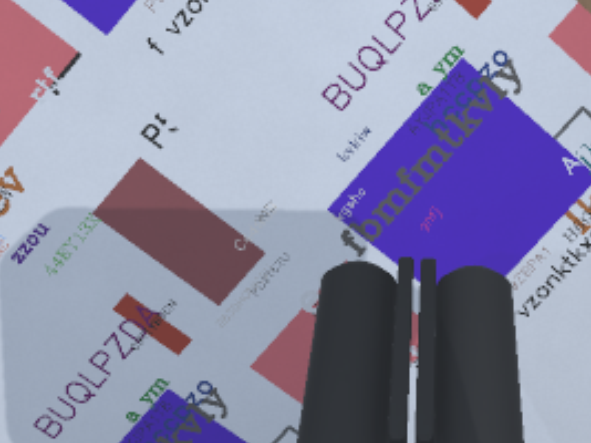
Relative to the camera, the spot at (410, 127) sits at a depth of 14 cm.
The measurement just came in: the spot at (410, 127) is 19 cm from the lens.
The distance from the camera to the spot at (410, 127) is 19 cm.
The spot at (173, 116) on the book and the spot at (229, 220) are 3 cm apart.
